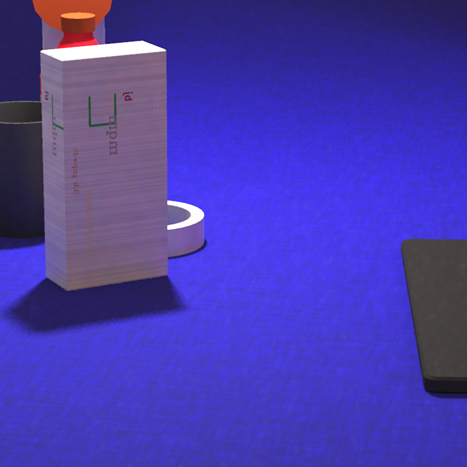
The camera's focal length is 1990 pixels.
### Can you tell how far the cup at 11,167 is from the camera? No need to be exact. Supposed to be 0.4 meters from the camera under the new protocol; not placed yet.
1.7 meters.

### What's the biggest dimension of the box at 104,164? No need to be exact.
0.2 meters.

